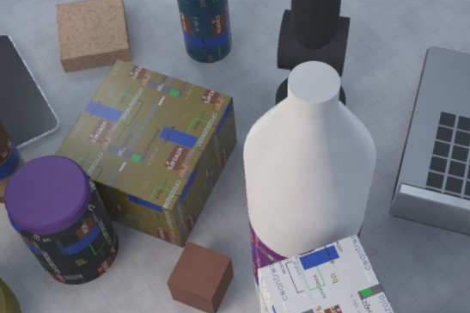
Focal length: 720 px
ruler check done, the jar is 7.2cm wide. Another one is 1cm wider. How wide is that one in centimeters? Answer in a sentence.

Going by the figure you gave, it's 8.2cm.

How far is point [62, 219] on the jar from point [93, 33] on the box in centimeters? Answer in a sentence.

I get 30cm.

